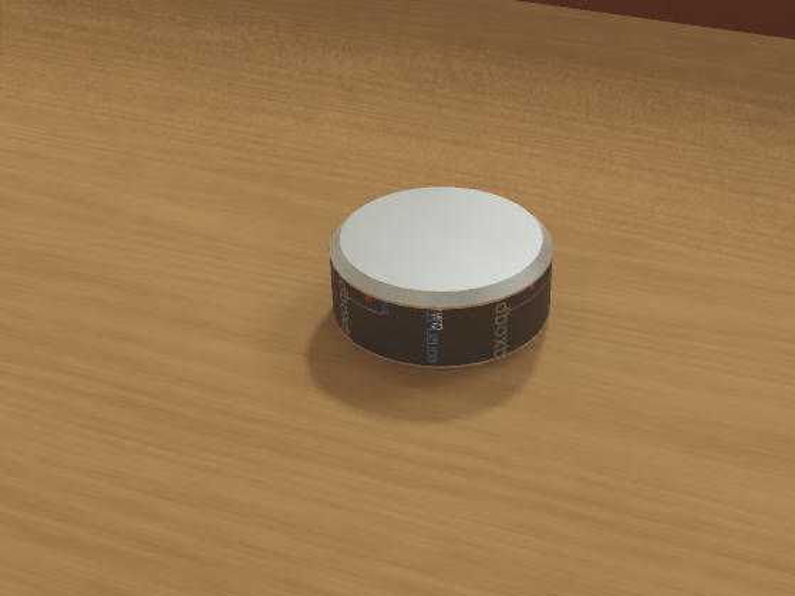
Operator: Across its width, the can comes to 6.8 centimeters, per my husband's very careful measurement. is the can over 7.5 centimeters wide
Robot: no
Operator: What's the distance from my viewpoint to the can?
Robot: 40.3 centimeters from the camera.
